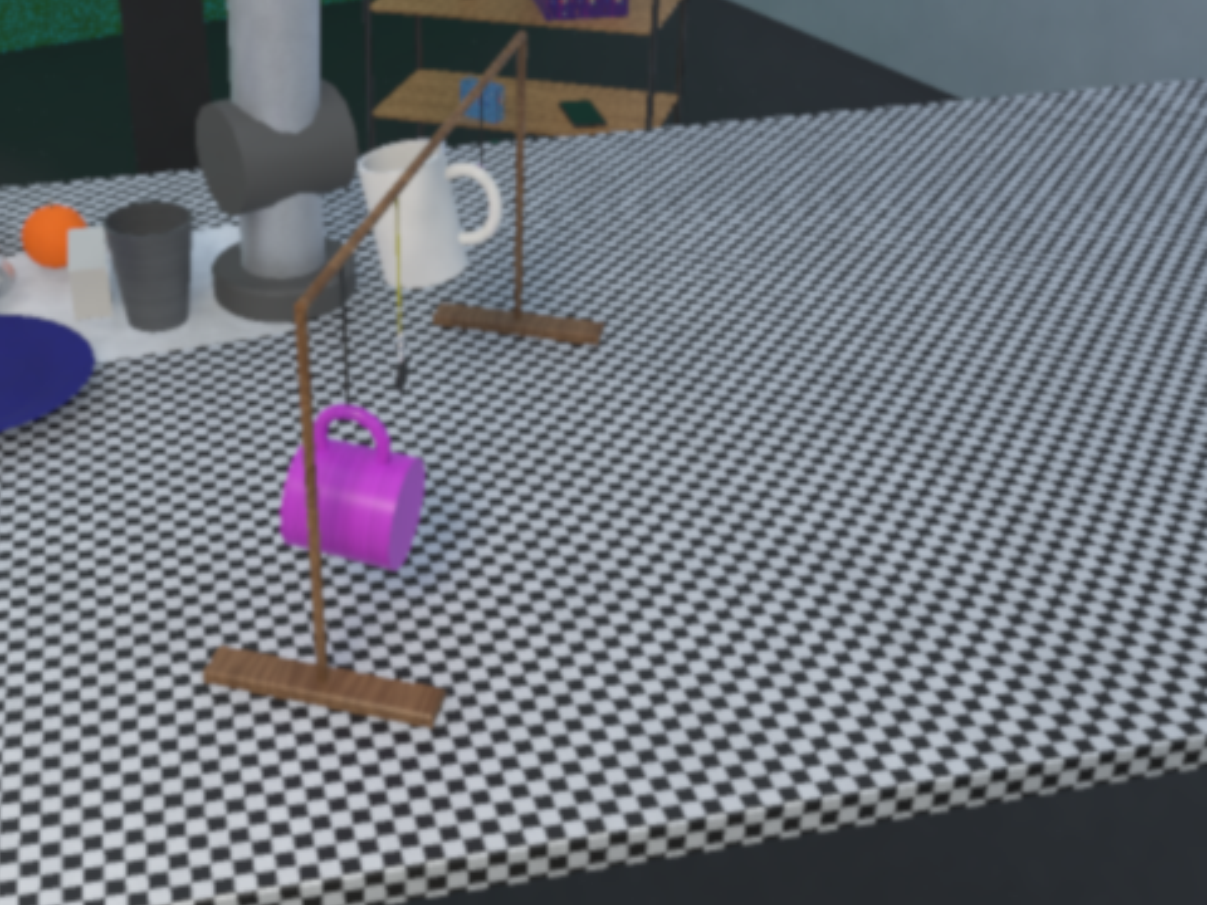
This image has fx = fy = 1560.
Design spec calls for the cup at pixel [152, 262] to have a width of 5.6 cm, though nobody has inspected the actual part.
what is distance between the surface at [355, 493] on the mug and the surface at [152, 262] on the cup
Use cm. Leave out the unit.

51.3

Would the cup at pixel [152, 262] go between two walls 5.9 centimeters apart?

No

